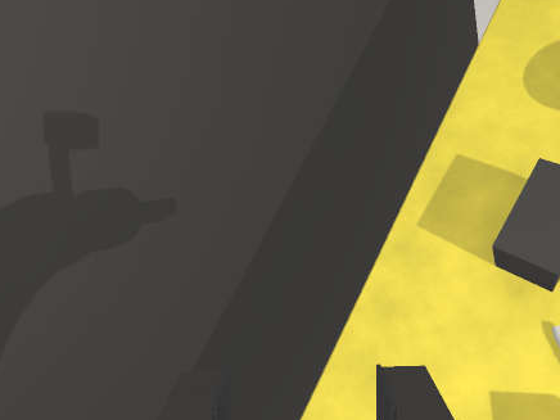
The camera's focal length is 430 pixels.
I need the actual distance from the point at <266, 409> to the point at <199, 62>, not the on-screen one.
78.4 cm
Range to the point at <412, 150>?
118.1 cm
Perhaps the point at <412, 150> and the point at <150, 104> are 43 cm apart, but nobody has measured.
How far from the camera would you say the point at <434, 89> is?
116.2 cm
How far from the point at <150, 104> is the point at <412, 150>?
85.3 cm
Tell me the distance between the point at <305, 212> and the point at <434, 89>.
60 cm
